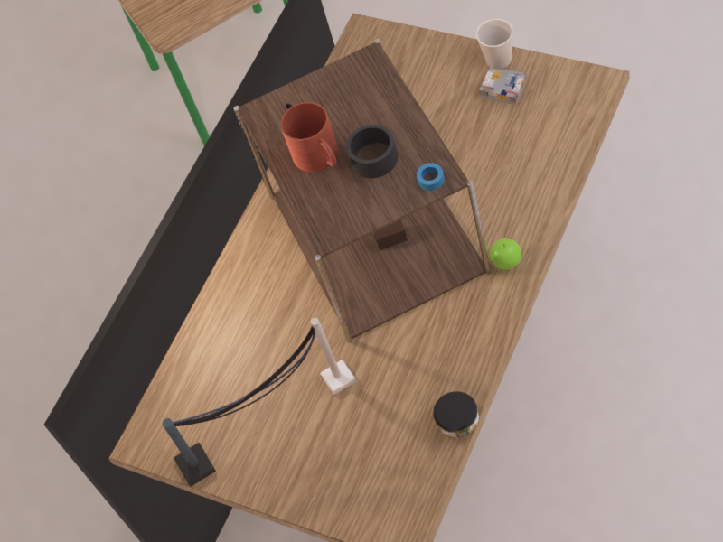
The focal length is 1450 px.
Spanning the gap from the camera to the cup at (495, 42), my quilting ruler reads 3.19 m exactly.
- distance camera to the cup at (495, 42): 3.19 m
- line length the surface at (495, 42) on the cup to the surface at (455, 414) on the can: 0.92 m
